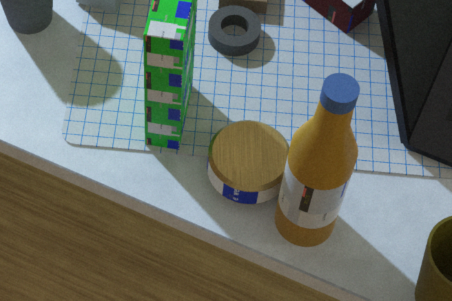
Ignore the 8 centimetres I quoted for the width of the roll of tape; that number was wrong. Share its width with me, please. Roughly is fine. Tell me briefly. 6 centimetres, roughly.
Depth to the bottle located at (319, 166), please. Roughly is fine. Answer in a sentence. That's 82 centimetres.
